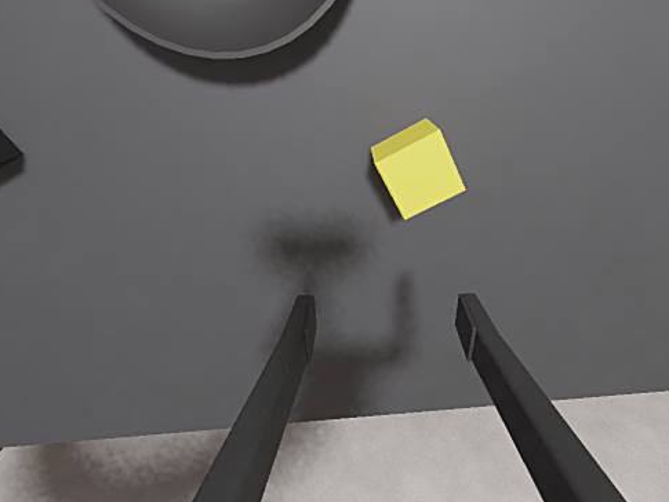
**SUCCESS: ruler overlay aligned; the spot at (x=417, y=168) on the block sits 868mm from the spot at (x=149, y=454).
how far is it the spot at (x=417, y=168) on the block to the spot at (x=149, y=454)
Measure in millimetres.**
868mm

